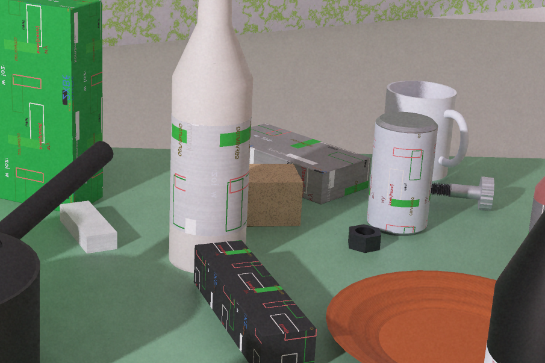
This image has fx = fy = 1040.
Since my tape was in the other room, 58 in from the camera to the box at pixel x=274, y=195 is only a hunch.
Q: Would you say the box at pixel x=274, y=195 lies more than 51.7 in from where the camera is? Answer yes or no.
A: no
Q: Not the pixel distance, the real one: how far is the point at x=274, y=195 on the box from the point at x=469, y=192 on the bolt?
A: 9.4 in
